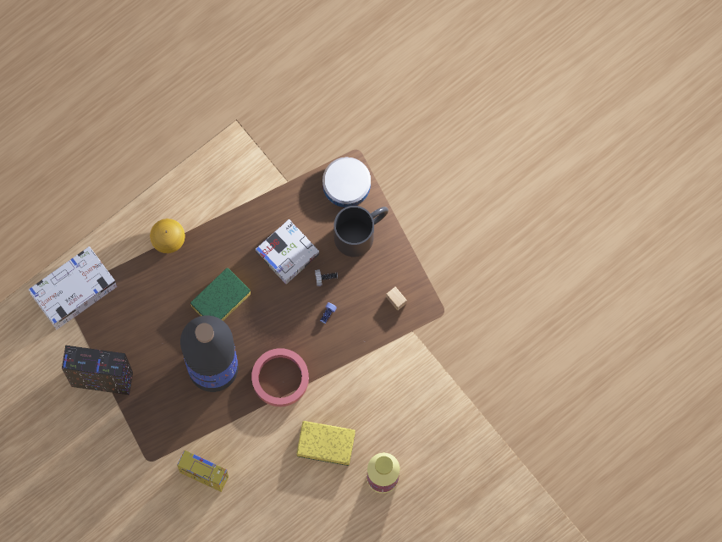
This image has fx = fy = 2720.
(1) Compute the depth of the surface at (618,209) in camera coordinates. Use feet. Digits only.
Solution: 17.9
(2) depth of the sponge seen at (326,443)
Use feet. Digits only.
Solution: 15.4
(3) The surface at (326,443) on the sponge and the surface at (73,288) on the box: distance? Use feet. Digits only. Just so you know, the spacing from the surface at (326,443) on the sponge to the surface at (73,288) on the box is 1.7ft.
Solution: 1.7
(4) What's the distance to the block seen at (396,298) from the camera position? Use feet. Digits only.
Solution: 15.7
